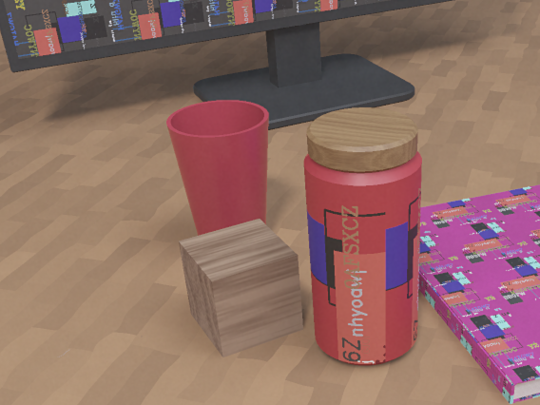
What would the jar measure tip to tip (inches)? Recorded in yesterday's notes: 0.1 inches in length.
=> About 6.1 inches, going by the photo. Is 0.1 inches a typo?
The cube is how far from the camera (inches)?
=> around 19.4 inches
